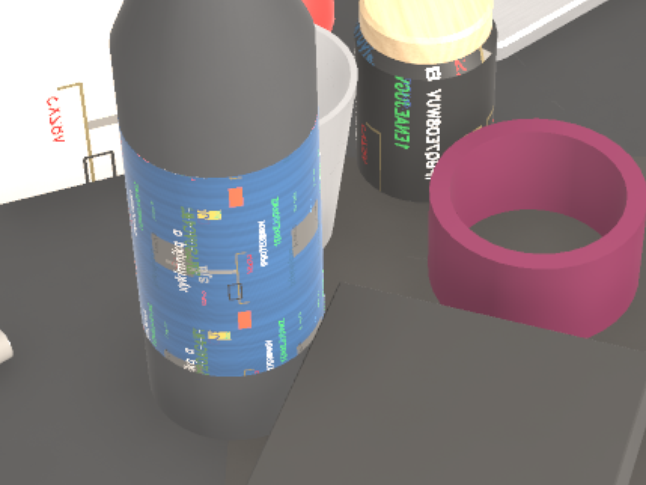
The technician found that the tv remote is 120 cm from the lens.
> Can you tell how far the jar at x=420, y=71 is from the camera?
92.2 cm.
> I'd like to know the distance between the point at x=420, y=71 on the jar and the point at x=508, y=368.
14.6 cm.
